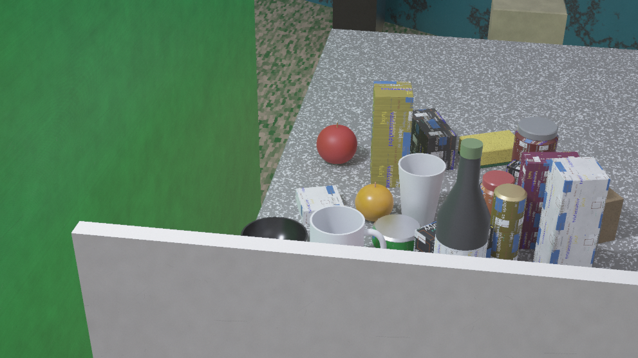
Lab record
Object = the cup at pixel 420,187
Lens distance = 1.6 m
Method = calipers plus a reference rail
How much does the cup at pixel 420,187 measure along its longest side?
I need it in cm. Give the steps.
Depth ≈ 160.0 cm, as given
Endpoints: (410, 216), (424, 154)
Span in pixels = √((424 - 410)² + (216 - 154)²) = 64 px
Focal length ≈ 900 px
Real span = depth · span in pixels / focal length = 160.0 · 64 / 900 = 11.4 cm
